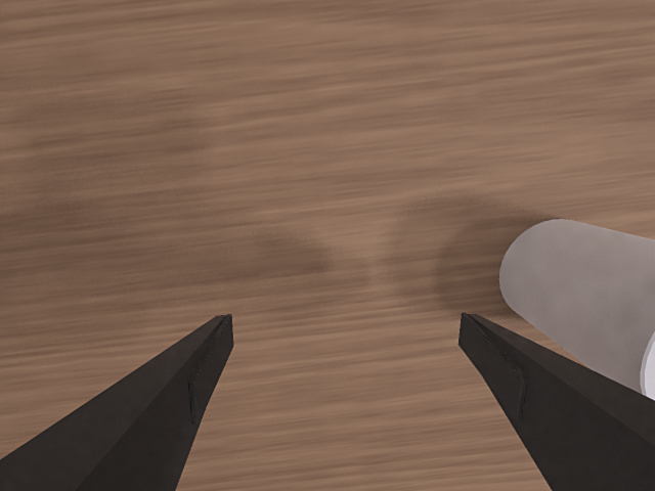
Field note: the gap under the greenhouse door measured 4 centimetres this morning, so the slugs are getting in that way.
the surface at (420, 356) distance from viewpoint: 19 centimetres
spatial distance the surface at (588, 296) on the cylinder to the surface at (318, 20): 15 centimetres
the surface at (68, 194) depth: 16 centimetres
